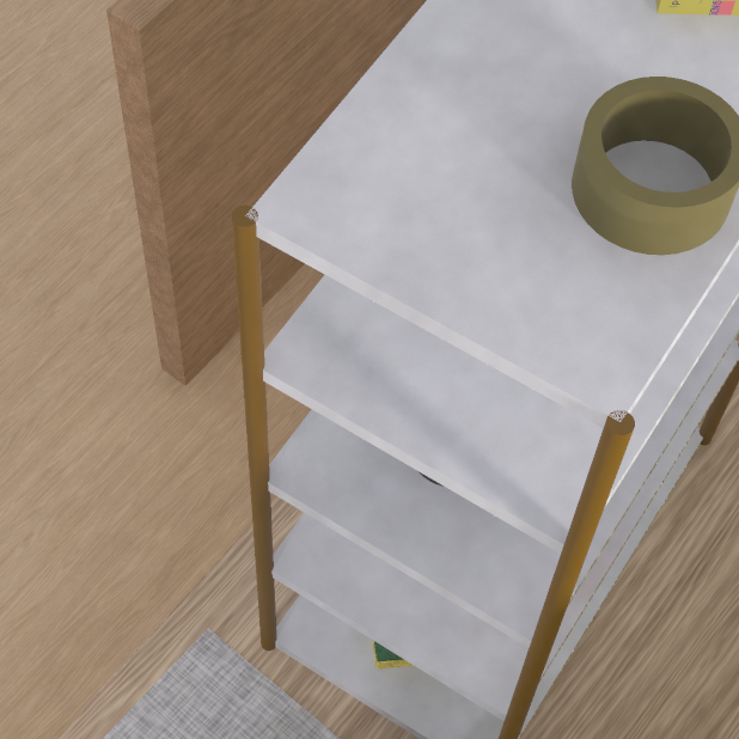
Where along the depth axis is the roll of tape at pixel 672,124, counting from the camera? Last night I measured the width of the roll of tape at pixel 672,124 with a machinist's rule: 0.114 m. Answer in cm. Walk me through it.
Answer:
True span ≈ 11.4 cm (given)
Opposite edges: (581, 139), (735, 191)
Span in pixels = √((735 - 581)² + (191 - 139)²) = 163 px
Focal length ≈ 1600 px
Distance from the camera = focal length · true span / span in pixels = 1600 · 11.4 / 163 = 111.9 cm
